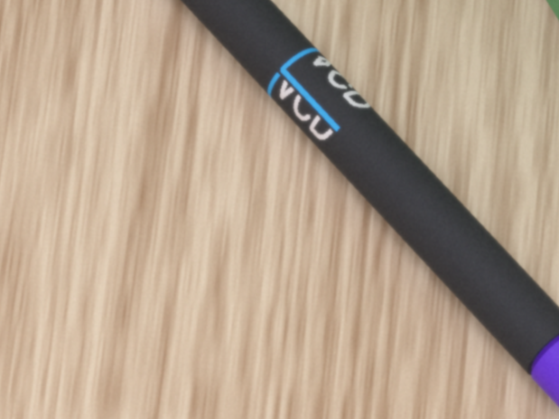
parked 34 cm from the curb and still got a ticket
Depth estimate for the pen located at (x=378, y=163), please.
Roughly 77.7 cm

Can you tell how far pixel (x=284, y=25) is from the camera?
Roughly 78.9 cm

